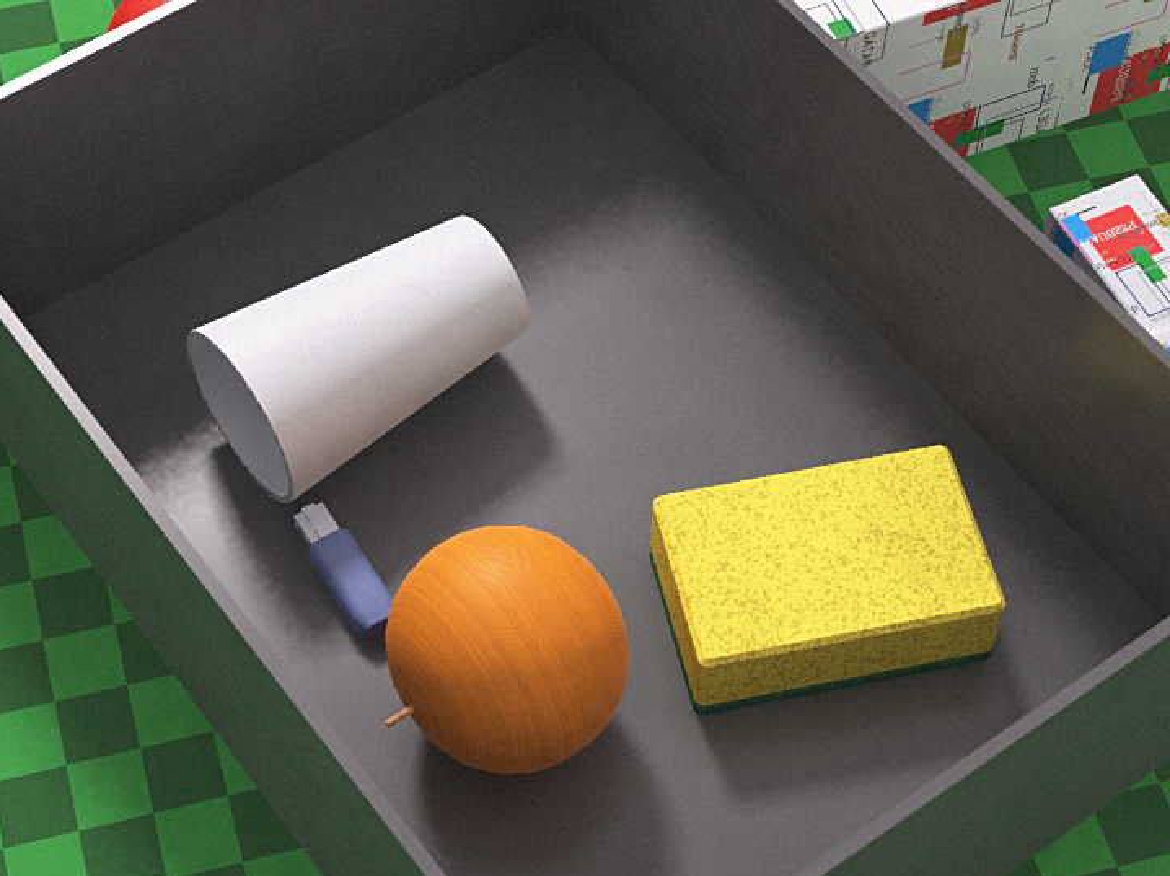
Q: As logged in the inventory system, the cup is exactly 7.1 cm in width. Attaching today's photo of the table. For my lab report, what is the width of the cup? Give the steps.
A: True span = 7.1 cm (given)
No estimate is needed, so the answer is 7.1 cm.
